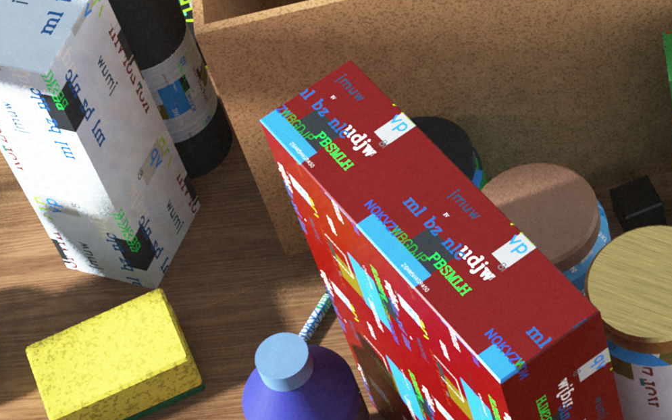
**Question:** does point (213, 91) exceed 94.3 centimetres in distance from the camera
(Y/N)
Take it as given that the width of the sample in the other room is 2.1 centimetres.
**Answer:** Y

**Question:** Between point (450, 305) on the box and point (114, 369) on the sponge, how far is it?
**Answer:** 37.7 centimetres

